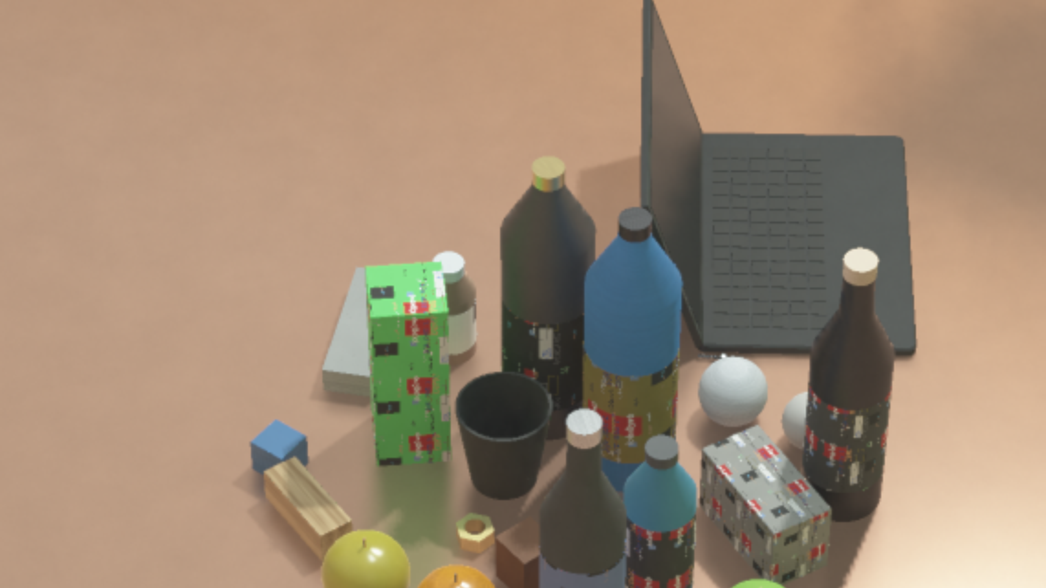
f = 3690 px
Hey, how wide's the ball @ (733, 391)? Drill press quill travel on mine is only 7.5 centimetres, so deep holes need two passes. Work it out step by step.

Distance ≈ 349.8 cm
Endpoints: (698, 392), (766, 392)
Size in the image = 766 - 698 = 68 px
Physical size = distance · size in the image / focal length = 349.8 · 68 / 3690 = 6.4 cm
